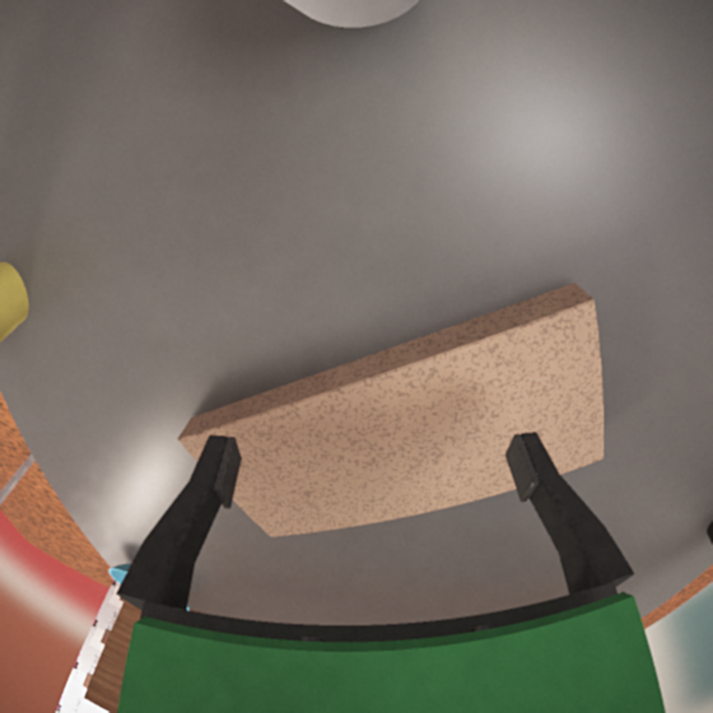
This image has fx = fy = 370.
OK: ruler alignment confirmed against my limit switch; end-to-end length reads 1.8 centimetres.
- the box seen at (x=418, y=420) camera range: 16.3 centimetres
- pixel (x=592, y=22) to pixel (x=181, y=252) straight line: 20.9 centimetres
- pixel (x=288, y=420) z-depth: 17.1 centimetres
